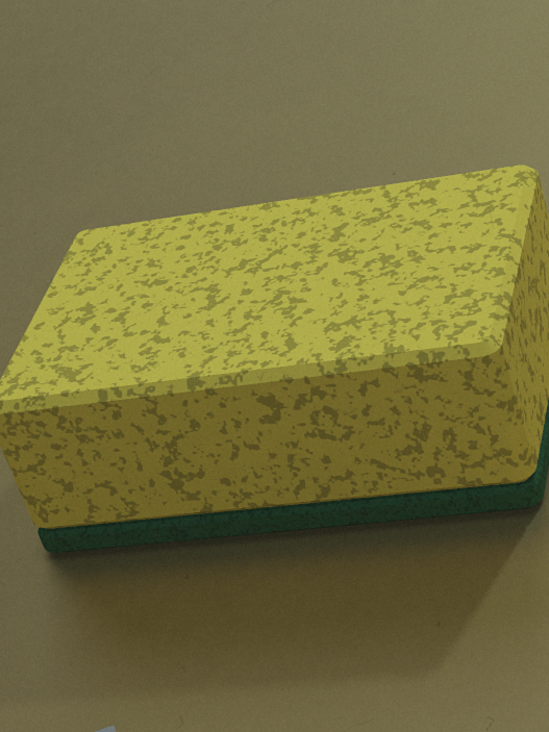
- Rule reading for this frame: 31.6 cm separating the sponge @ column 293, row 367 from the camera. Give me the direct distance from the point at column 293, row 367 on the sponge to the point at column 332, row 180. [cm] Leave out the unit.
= 11.7
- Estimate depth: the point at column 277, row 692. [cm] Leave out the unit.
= 30.3
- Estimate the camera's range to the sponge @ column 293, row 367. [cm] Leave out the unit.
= 31.6
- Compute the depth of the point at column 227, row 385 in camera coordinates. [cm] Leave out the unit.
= 31.9
